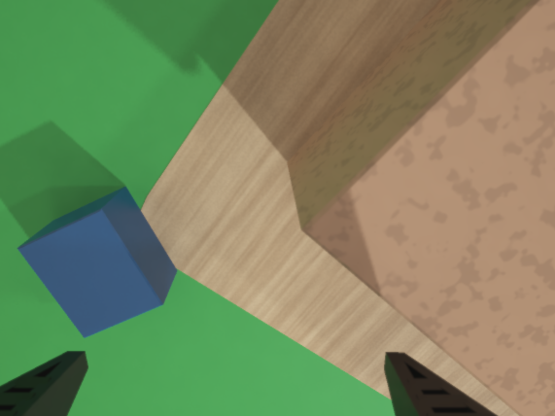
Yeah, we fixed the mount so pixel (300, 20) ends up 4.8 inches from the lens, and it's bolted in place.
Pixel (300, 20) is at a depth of 4.8 inches.
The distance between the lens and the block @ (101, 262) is 4.8 inches.
